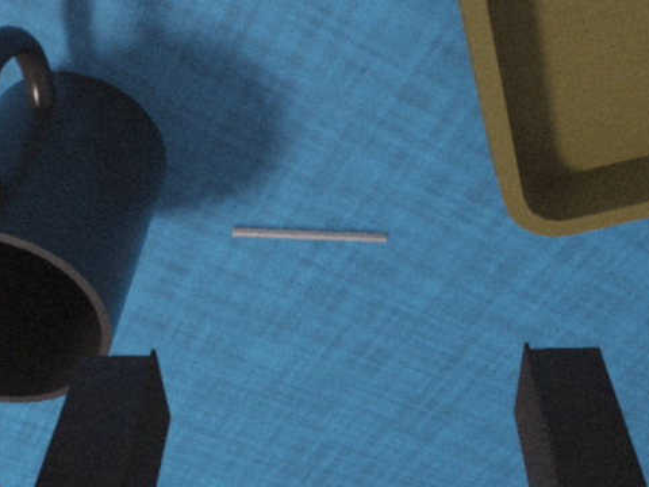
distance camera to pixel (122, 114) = 31 cm
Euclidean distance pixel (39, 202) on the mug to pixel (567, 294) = 23.9 cm
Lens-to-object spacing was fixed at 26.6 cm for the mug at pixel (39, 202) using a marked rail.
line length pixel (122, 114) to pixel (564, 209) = 18.4 cm
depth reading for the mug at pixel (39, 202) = 26.6 cm
